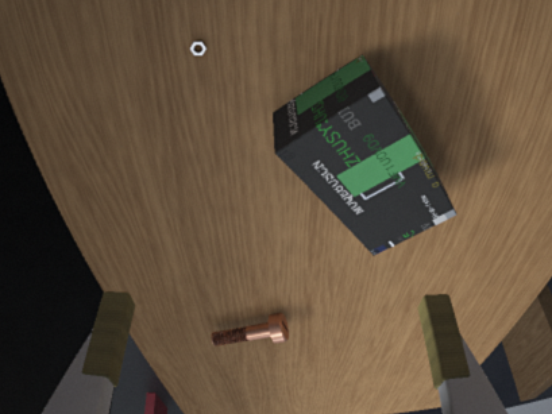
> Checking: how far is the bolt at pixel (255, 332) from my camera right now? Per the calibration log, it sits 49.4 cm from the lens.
49.4 cm
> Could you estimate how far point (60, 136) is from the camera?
approx. 31.2 cm
